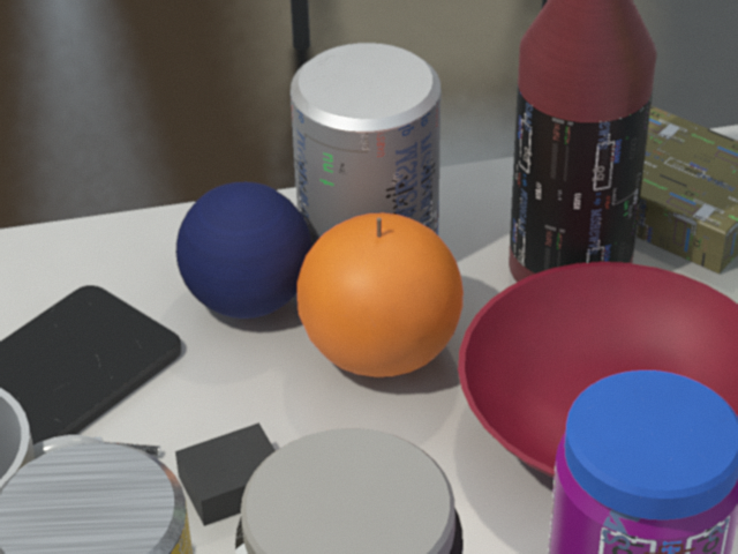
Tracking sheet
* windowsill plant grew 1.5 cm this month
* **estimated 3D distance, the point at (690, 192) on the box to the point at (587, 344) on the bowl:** 11 cm
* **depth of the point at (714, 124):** 240 cm
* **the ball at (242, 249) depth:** 80 cm
